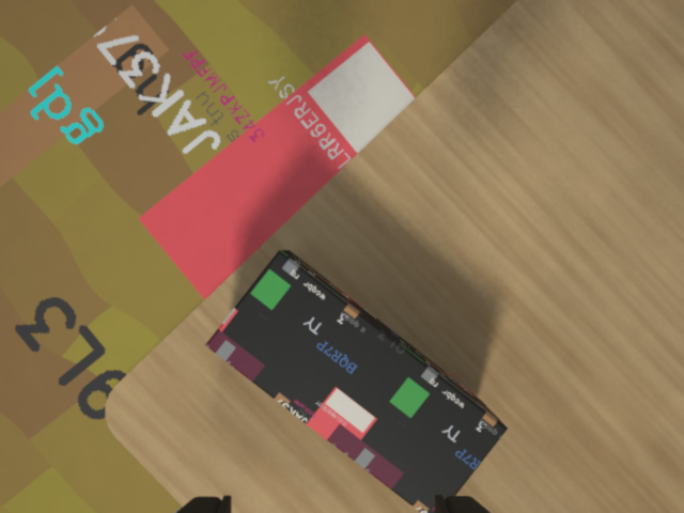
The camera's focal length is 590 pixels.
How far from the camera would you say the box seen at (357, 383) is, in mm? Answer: 171 mm
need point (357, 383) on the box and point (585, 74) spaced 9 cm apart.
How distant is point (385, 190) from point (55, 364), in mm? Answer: 132 mm
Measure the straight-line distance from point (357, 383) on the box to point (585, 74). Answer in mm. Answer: 136 mm
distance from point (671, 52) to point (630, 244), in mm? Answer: 69 mm
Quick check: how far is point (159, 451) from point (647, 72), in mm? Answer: 219 mm
